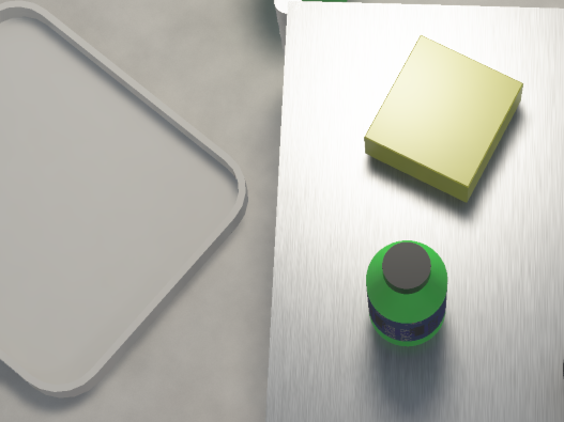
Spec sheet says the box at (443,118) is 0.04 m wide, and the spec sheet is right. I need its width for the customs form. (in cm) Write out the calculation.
Physical size = 4.0 cm (from the question)
So the width is 4.0 cm.
